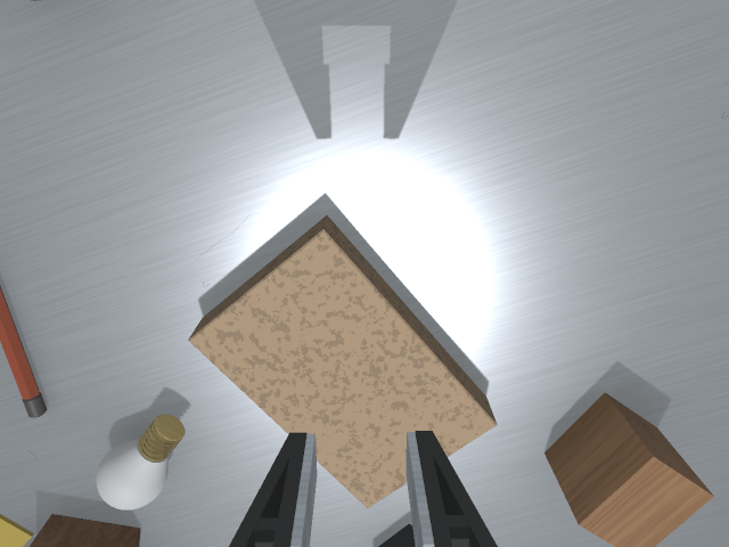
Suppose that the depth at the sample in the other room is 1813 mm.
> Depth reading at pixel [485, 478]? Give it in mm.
297 mm
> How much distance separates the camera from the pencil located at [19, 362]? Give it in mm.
261 mm
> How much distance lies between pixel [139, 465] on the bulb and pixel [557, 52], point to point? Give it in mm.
268 mm
